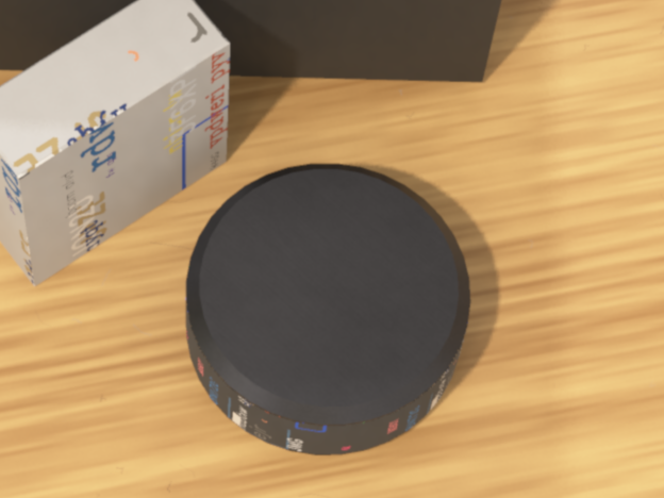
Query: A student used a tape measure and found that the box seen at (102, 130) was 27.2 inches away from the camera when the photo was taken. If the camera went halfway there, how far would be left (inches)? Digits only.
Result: 13.6
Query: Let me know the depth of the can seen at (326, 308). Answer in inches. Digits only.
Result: 28.2
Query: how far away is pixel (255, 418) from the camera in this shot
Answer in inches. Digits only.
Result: 28.2
